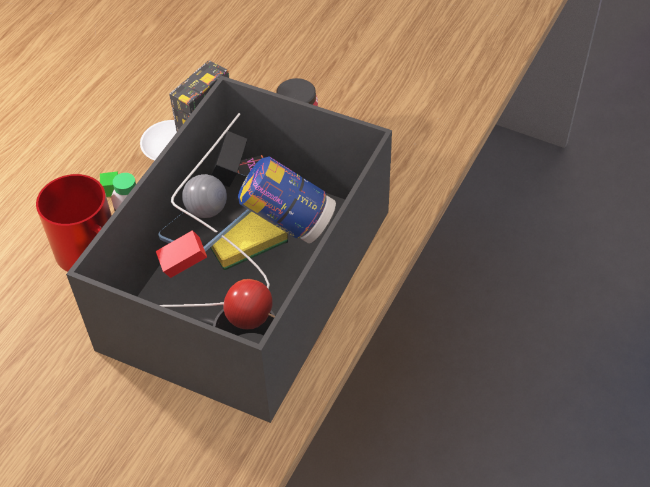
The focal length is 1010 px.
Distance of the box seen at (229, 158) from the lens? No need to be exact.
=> About 1.4 meters from the camera.
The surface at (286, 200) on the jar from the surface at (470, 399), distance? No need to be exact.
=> About 0.9 meters.
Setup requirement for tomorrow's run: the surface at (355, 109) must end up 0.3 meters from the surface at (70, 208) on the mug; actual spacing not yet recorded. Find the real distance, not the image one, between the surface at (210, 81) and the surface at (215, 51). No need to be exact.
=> approx 0.3 meters
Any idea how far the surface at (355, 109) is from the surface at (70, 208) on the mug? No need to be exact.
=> About 0.5 meters apart.
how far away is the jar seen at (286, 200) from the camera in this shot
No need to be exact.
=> The jar seen at (286, 200) sits about 1.3 meters away.
